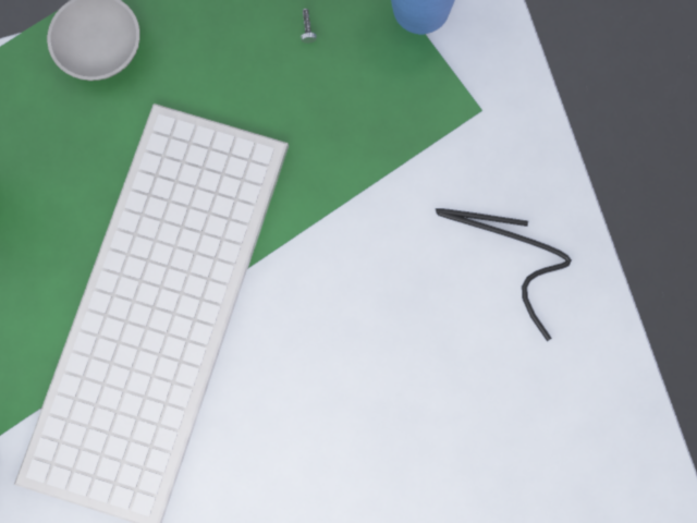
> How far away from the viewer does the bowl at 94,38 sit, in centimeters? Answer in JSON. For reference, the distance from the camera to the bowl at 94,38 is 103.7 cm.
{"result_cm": 103.7}
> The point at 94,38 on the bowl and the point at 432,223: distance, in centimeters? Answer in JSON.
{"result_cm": 42.3}
